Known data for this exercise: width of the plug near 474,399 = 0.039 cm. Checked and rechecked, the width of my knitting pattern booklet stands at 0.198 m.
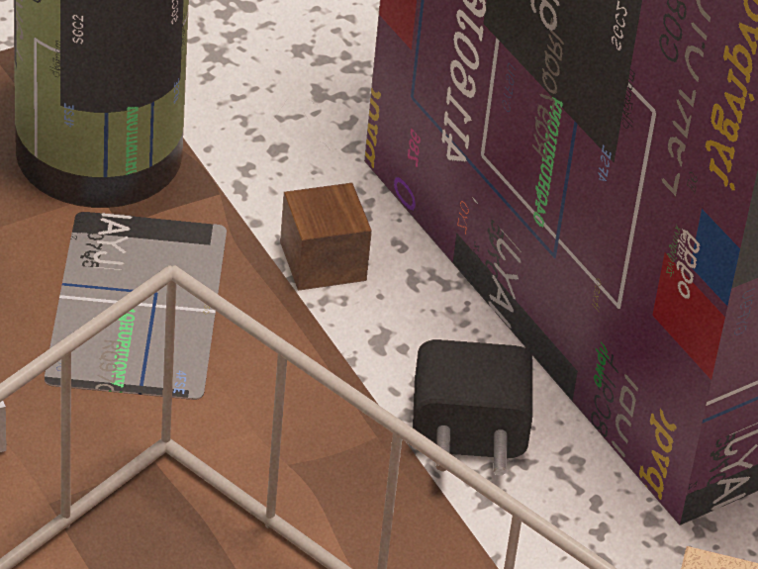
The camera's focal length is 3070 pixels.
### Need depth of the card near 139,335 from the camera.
The camera is 1.055 m from the card near 139,335.

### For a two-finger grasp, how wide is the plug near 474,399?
That 0.039 cm doesn't fit this picture. I'd estimate 0.039 m.

